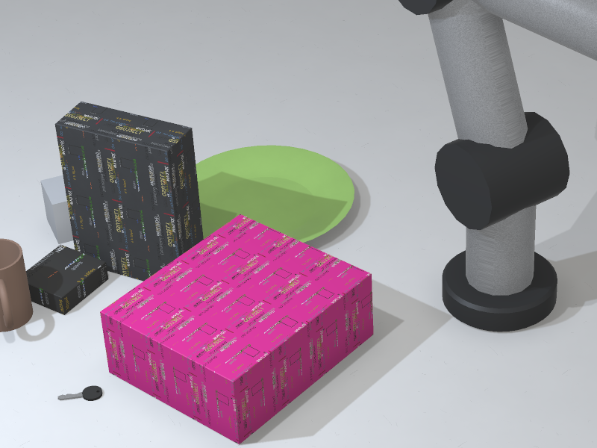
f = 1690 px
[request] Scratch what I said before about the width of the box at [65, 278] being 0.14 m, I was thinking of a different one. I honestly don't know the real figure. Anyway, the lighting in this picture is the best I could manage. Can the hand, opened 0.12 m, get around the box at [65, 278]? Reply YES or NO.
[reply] YES
